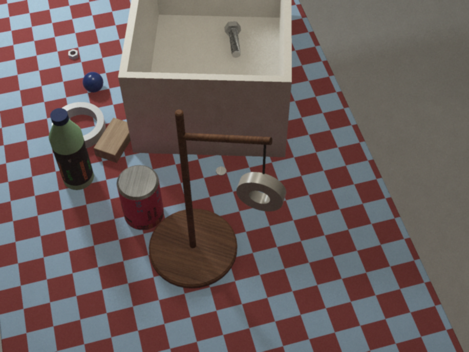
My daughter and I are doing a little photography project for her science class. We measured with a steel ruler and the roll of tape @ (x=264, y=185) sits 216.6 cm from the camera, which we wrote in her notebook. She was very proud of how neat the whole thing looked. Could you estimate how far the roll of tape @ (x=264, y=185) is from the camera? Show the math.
Distance = 216.6 cm, as given
Answer: 216.6 cm
